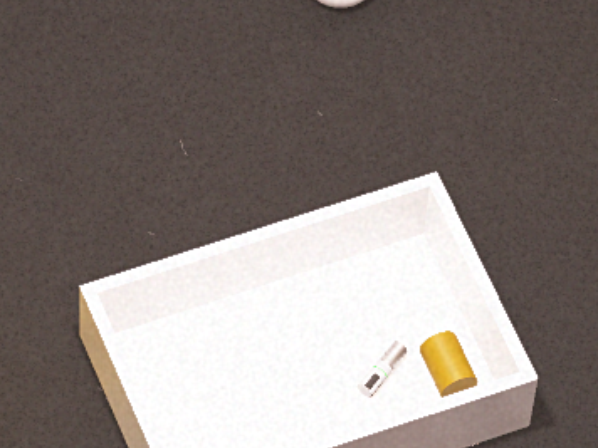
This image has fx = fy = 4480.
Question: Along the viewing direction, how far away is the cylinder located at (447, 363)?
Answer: Roughly 349 centimeters from the viewpoint.

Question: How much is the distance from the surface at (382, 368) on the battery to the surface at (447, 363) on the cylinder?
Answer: Somewhere around 5 centimeters.

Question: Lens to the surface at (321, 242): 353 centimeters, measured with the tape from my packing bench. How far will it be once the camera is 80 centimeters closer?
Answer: That comes to 273 centimeters.

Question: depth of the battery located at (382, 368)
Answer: That's 350 centimeters.

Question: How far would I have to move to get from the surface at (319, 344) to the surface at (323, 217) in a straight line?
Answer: I get 10 centimeters.

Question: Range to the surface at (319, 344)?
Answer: The depth is 353 centimeters.

